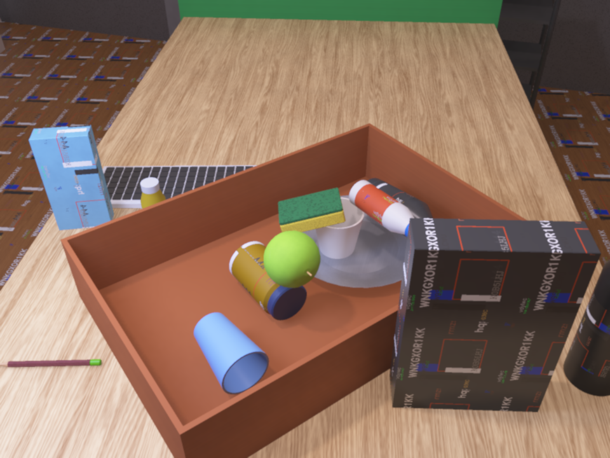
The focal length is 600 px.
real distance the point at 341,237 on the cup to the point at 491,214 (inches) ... 9.6
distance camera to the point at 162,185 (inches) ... 46.8
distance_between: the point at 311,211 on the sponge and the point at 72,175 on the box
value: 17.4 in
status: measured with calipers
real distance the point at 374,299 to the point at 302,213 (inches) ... 7.3
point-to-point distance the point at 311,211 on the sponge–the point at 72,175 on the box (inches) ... 17.4
